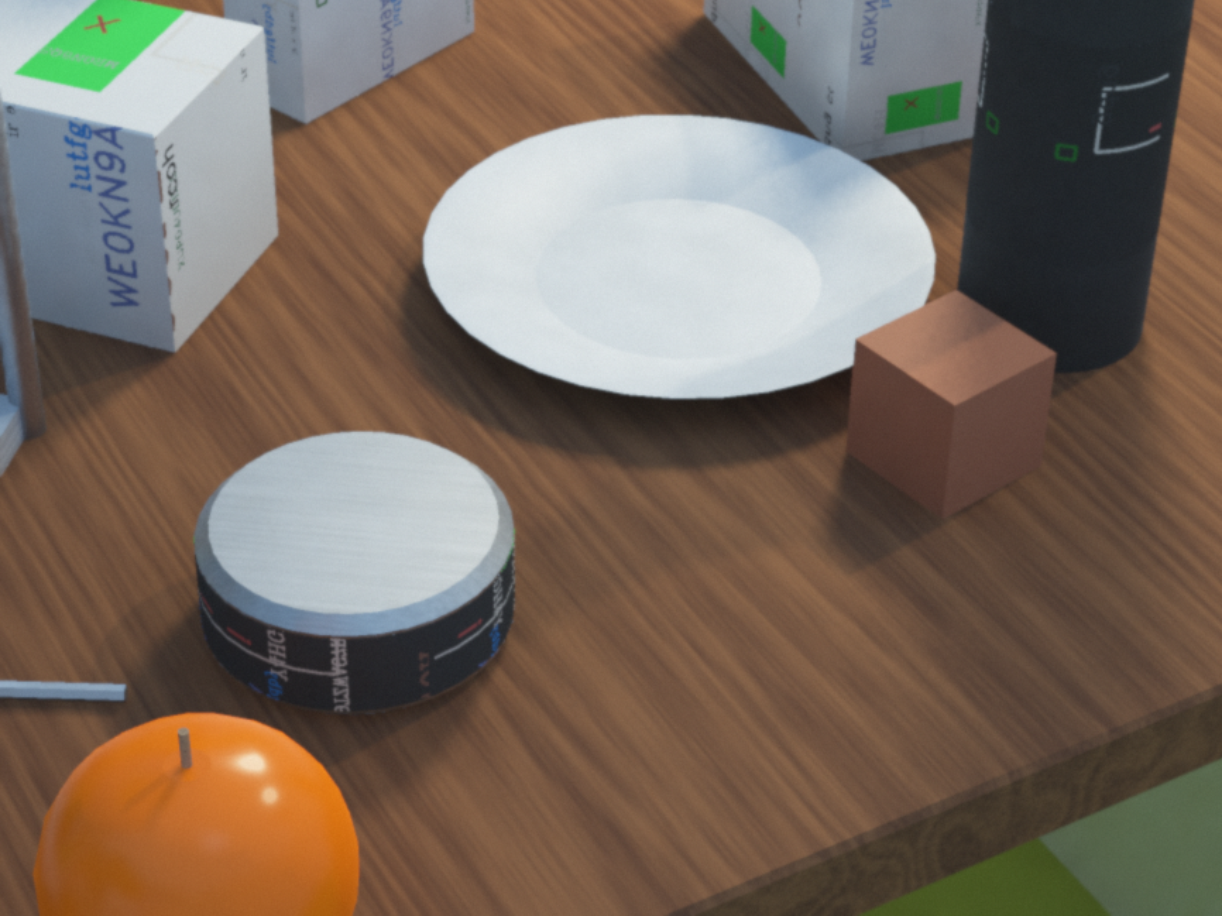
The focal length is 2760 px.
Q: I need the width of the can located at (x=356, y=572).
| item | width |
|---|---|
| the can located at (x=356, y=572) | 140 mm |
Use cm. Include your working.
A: Real span ≈ 14.0 cm (your figure)
Answer: 14.0 cm
